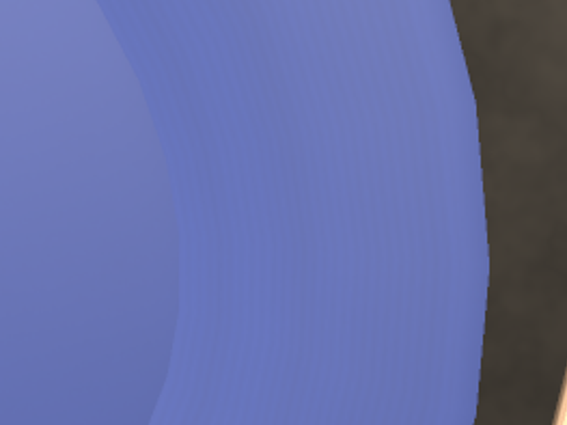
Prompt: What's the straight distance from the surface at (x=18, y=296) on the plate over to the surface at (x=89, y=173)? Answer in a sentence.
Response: Going straight from the surface at (x=18, y=296) on the plate to the surface at (x=89, y=173) covers 22mm.

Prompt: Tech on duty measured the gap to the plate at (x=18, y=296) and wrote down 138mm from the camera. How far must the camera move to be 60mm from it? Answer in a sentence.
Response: It works out to 78mm.

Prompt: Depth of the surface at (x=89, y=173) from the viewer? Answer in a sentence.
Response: In camera coordinates, the surface at (x=89, y=173) has a depth of 132mm.

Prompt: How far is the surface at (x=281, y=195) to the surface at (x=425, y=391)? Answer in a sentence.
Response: Measured in 3D, the distance from the surface at (x=281, y=195) to the surface at (x=425, y=391) is 32mm.

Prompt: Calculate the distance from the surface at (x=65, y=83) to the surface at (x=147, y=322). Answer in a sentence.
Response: The 3D distance between the surface at (x=65, y=83) and the surface at (x=147, y=322) comes to 34mm.

